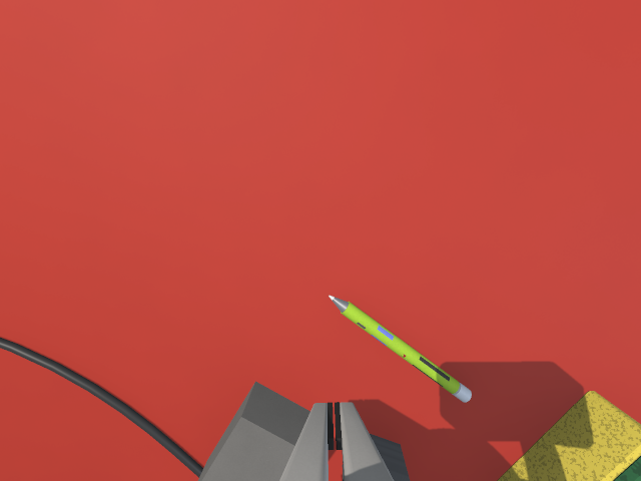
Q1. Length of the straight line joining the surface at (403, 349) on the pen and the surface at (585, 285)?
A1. Looks like 3.8 inches.

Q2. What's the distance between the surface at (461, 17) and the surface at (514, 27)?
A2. Around 0.9 inches.

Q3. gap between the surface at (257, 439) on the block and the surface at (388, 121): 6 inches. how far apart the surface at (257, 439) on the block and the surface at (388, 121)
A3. It comes to 6 inches.

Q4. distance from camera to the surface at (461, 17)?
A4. It's 4.7 inches away.

